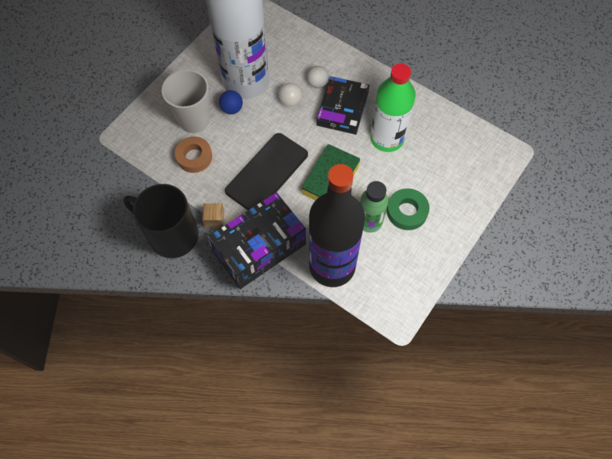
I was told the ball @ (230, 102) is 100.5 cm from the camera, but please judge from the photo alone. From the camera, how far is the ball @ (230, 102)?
111 cm
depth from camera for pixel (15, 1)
125.8 cm
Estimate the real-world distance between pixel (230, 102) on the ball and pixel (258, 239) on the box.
28.3 cm
